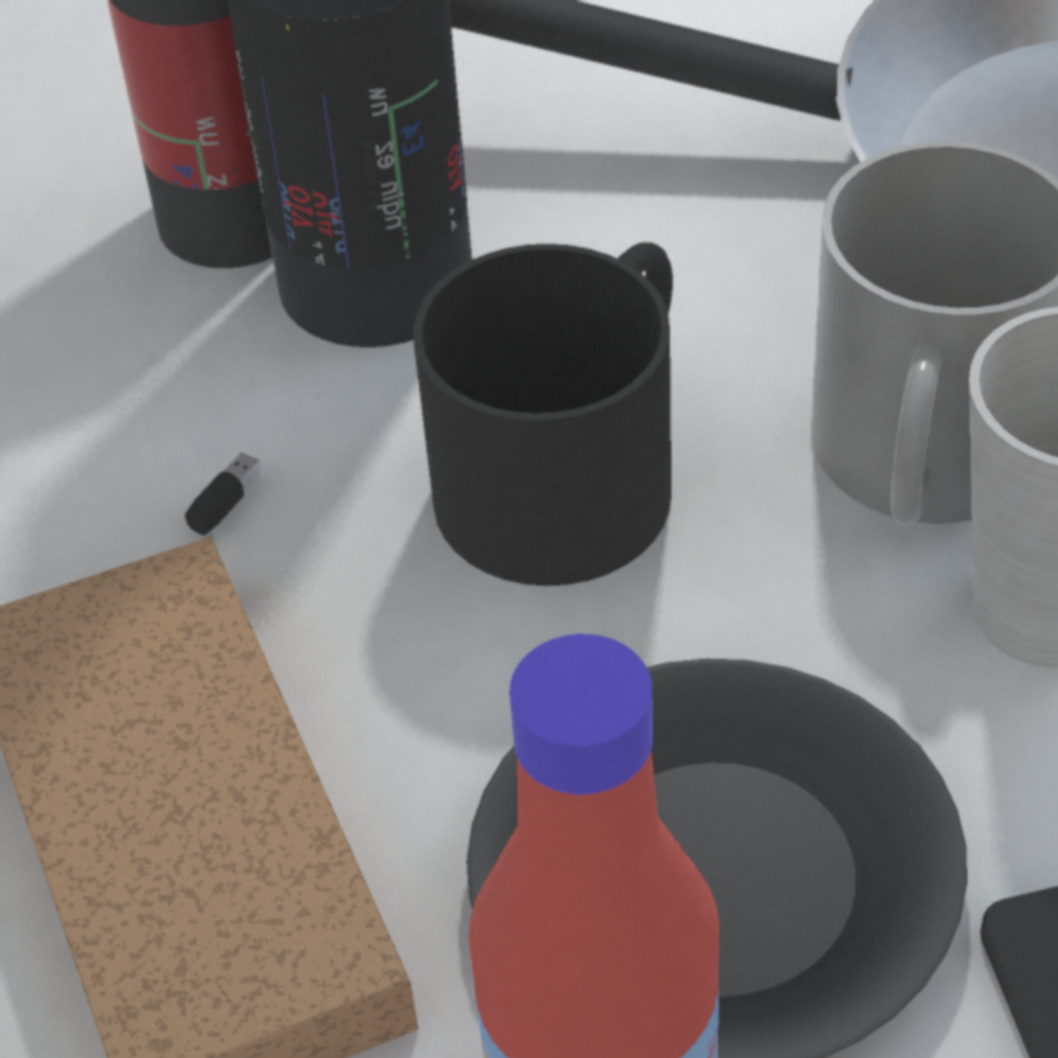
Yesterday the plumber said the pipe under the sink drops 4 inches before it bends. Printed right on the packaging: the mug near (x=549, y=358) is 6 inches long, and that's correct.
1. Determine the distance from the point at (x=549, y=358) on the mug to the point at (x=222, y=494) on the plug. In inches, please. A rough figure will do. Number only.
6
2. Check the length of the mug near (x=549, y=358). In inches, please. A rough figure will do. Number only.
6
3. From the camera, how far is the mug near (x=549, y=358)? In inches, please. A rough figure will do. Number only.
44
